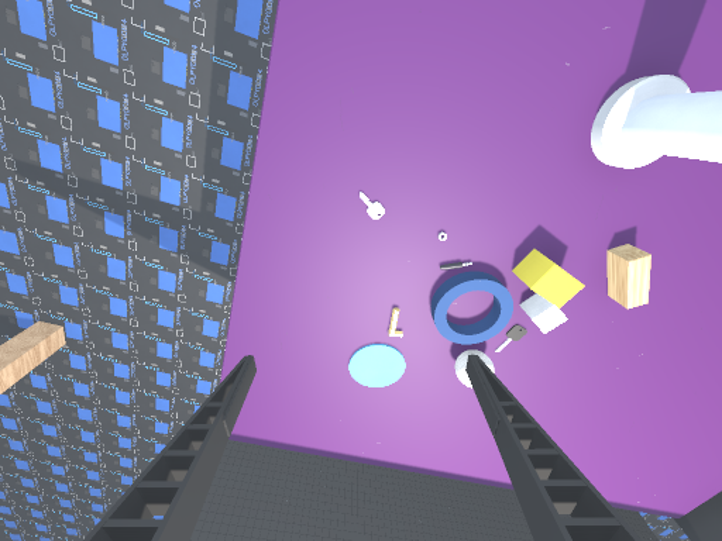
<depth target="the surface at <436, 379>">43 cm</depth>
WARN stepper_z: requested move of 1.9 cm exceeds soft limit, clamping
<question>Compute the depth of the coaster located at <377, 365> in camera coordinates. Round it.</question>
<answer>The camera is 41 cm from the coaster located at <377, 365>.</answer>
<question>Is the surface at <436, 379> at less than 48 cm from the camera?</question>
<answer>yes</answer>
